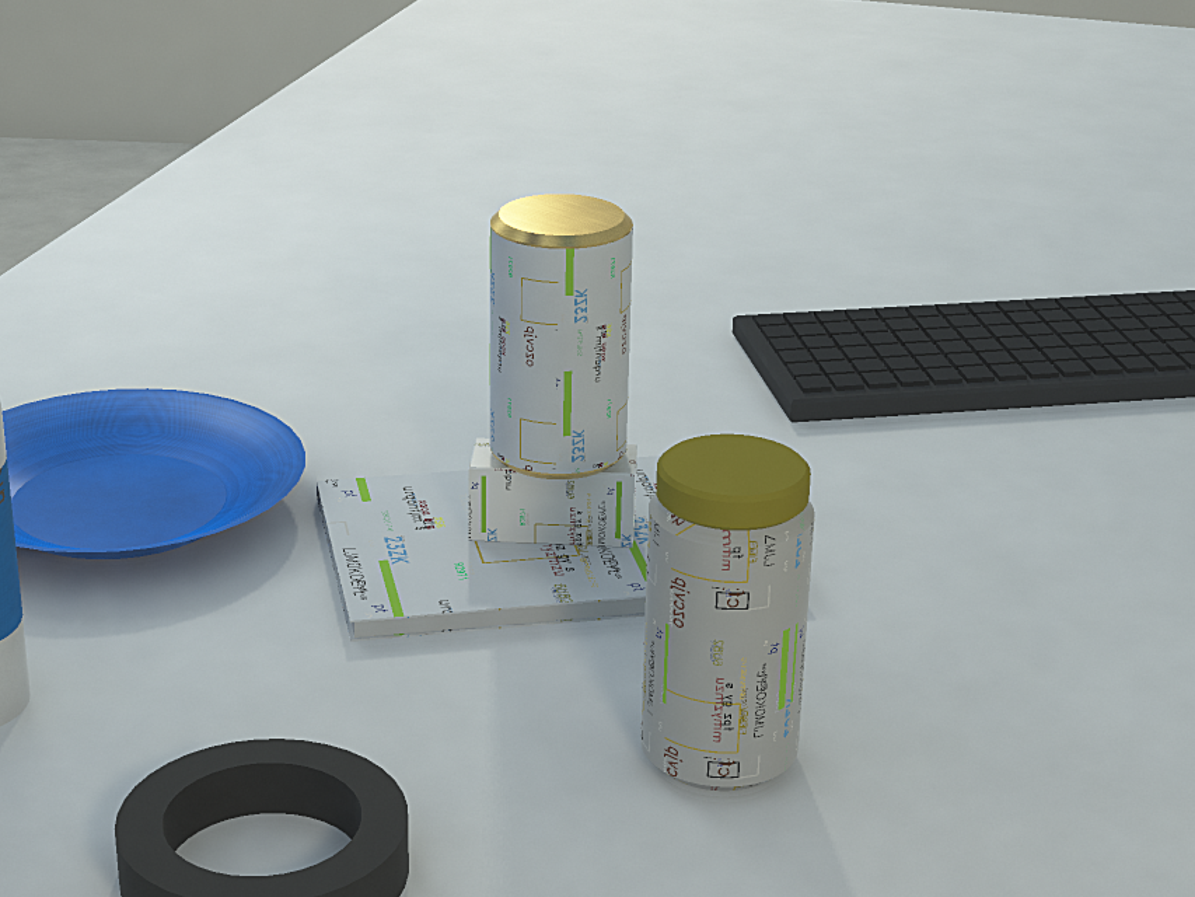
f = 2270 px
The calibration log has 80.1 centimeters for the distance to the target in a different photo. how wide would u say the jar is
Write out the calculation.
Depth: about 90.7 cm
Endpoints: (647, 608), (808, 616)
Apparent span = sqrt((808 - 647)^2 + (616 - 608)^2) = 161 px
Physical span = depth * apparent span / focal length = 90.7 * 161 / 2270 = 6.4 cm
